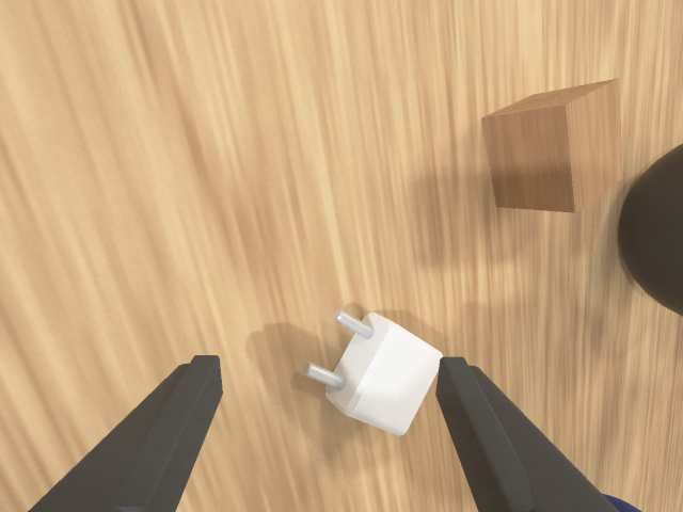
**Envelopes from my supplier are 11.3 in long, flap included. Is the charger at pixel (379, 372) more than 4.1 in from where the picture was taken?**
yes

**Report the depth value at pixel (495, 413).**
2.9 in

